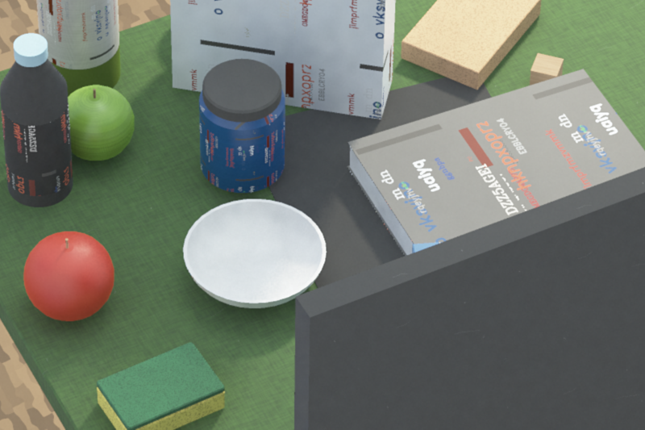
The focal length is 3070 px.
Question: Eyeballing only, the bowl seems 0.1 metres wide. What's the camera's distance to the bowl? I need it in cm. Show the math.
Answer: Actual size: about 12.7 cm
Endpoints: (184, 253), (325, 253)
Size in pixels = 325 - 184 = 141 px
Distance from the camera = focal length * actual size / size in pixels = 3070 * 12.7 / 141 = 276.5 cm
